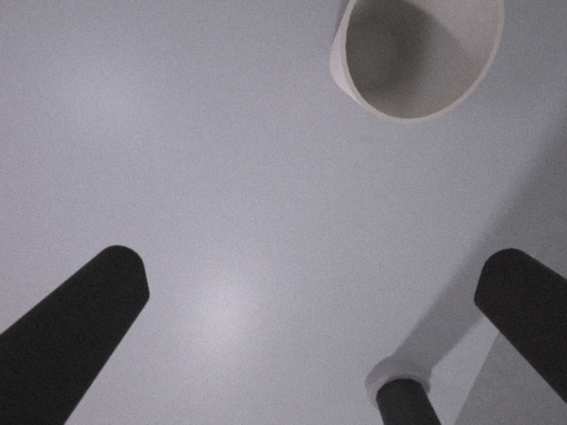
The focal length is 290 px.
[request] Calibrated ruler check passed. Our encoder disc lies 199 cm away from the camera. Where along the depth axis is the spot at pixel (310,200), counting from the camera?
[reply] 31 cm
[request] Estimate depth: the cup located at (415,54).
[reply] 23 cm
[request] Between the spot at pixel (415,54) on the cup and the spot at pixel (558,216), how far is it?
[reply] 124 cm
